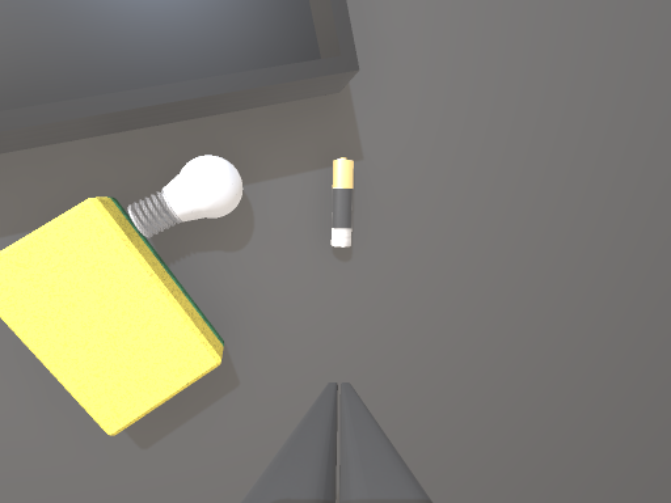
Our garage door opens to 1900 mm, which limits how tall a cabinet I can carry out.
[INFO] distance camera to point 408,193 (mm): 214
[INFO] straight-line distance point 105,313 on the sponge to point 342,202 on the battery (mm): 117
